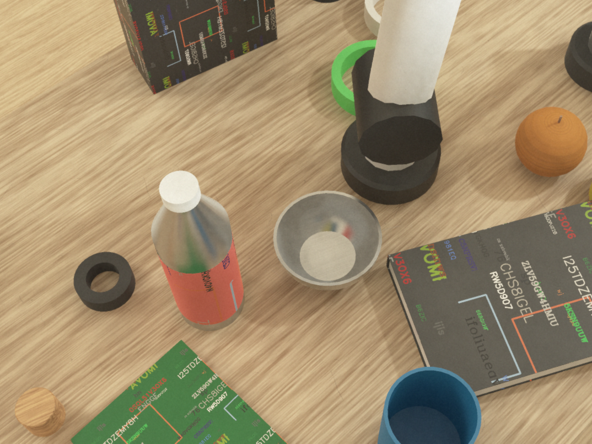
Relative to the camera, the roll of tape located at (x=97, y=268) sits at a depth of 31.7 inches.
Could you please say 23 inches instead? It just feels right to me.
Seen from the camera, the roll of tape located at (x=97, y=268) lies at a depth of 31.7 inches.
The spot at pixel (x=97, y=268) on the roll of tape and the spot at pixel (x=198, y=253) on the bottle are 7.6 inches apart.
